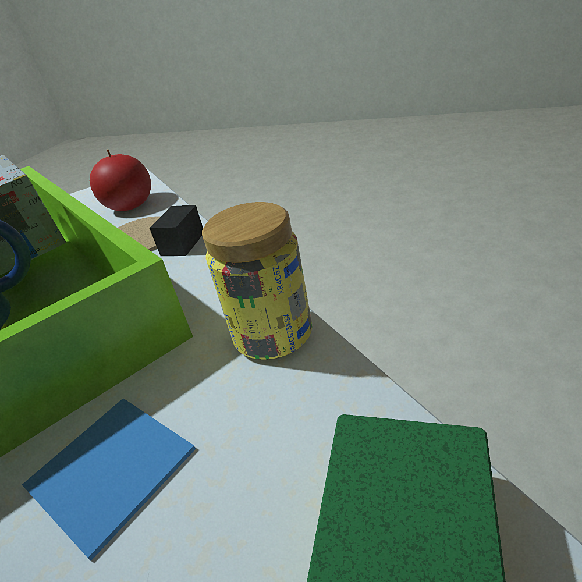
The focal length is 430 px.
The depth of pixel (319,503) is 22.5 cm.
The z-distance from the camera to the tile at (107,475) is 25.5 cm.
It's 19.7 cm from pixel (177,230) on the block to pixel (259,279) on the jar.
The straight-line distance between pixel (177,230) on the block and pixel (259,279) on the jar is 19.7 cm.
